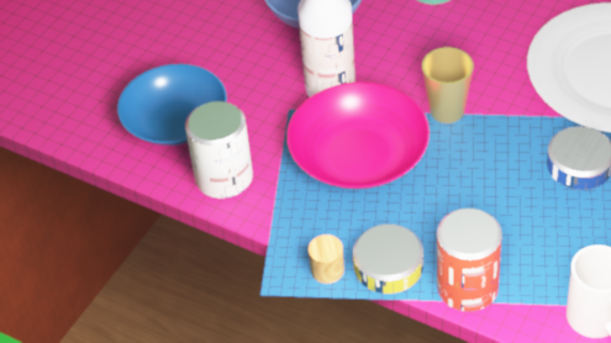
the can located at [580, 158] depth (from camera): 177 cm
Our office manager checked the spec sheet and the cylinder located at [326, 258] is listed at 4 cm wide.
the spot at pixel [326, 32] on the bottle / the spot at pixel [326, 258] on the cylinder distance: 32 cm
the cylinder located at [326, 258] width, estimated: 4 cm
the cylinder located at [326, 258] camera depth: 174 cm
